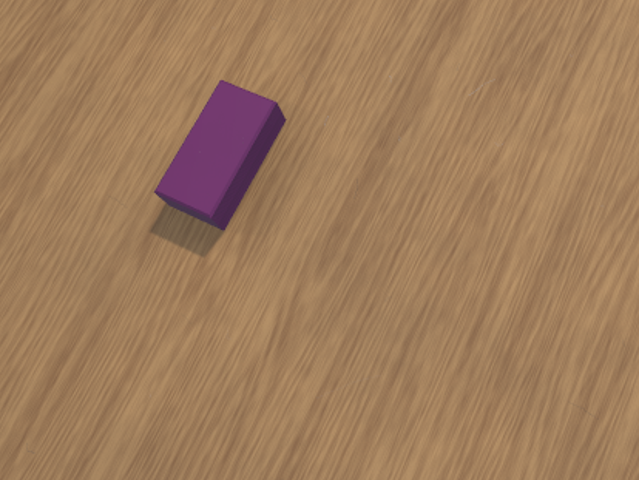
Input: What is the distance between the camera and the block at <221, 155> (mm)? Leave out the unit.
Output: 354
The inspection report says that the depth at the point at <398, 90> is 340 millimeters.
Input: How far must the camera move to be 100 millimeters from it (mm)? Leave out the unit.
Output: 240
